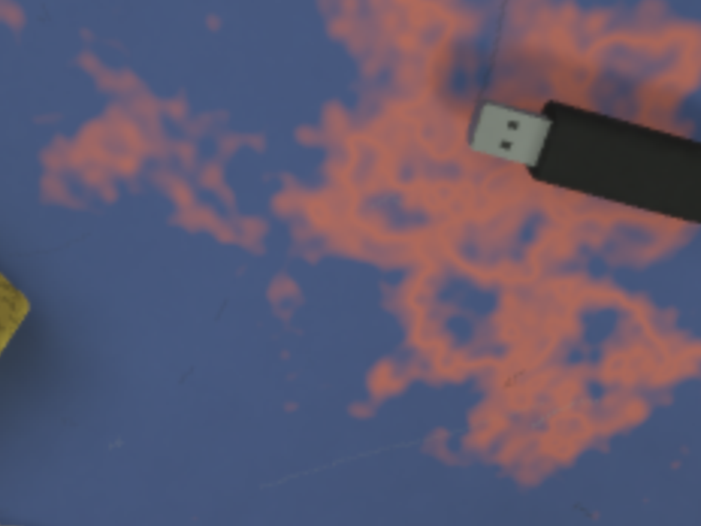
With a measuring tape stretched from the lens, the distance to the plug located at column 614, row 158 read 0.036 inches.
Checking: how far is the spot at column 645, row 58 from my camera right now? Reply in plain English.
Depth: 6.4 inches.
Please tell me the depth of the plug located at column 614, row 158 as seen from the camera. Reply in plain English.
It looks closer to 6.2 inches, so I'd double-check that 0.036 inches.
